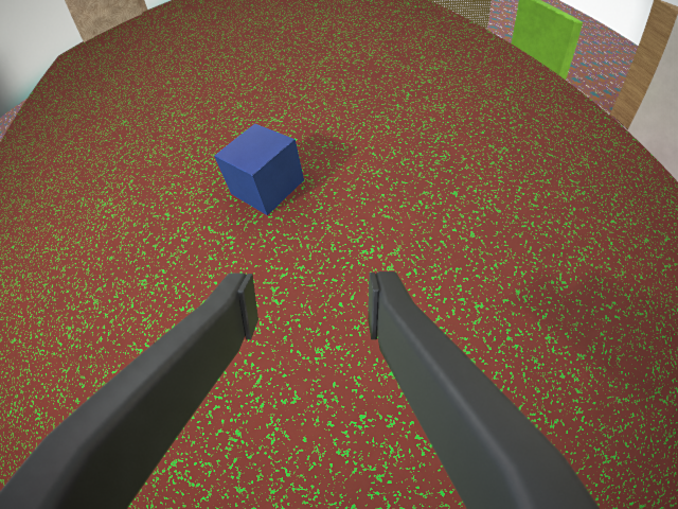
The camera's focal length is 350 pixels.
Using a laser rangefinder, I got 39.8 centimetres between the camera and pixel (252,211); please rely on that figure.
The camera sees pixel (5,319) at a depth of 34.1 centimetres.
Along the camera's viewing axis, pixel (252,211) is 39.8 centimetres out.
